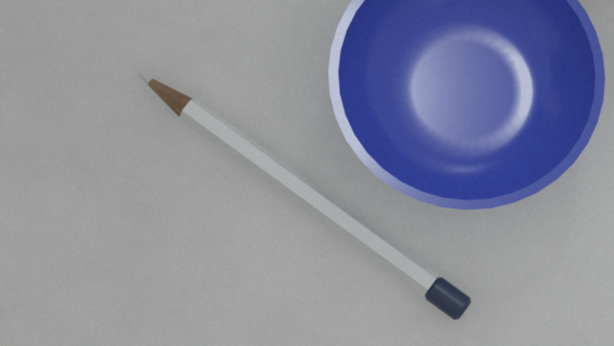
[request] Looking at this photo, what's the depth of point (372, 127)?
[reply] ~59.7 cm
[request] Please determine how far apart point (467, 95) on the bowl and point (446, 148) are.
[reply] ~1.9 cm
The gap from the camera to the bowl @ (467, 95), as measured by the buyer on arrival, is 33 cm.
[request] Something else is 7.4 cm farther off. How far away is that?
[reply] 40.4 cm
